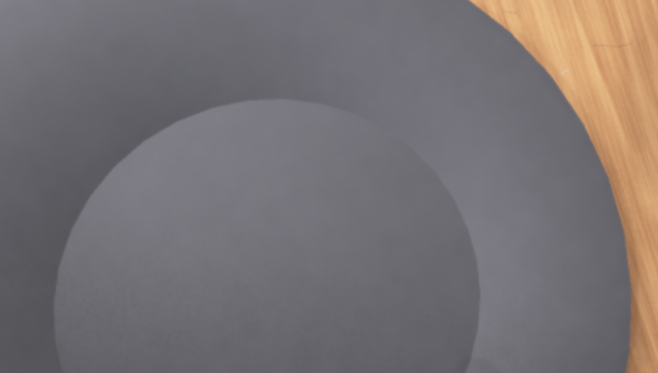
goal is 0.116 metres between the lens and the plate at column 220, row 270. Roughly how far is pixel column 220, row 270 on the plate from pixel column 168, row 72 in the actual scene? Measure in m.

0.051

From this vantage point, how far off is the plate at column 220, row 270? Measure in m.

0.144

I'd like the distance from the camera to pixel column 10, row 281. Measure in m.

0.141

